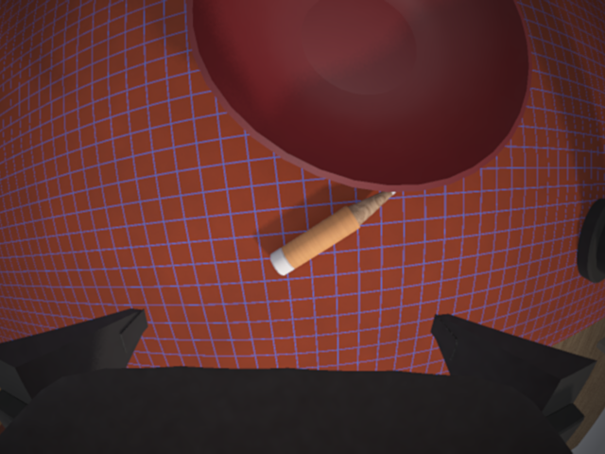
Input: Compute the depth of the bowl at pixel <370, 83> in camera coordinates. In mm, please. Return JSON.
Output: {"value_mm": 161}
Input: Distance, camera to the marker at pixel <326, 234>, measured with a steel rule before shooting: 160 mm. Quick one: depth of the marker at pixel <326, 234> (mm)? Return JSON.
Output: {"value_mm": 160}
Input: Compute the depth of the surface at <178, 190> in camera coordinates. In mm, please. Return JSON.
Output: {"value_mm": 166}
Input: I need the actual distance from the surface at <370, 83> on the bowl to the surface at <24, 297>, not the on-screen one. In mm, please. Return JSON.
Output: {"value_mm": 360}
